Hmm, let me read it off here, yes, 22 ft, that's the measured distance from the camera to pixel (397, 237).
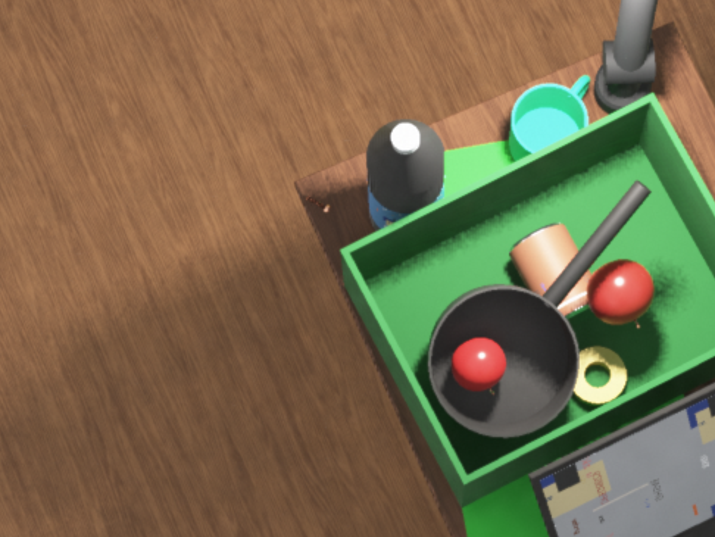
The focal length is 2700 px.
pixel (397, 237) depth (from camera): 22 ft
